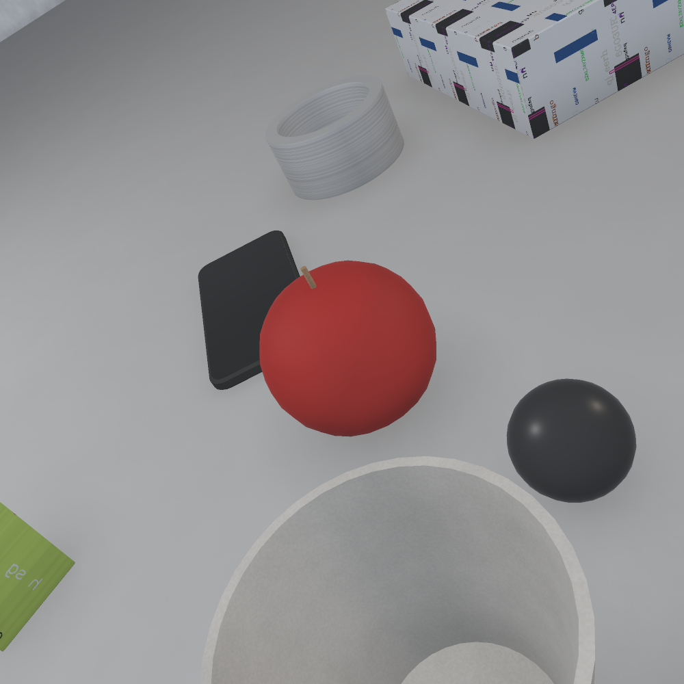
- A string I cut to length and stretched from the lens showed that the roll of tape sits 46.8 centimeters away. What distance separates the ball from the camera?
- 21.3 centimeters
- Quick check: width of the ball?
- 4.1 centimeters
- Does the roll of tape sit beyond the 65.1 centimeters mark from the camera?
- Nope
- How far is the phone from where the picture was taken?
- 41.9 centimeters
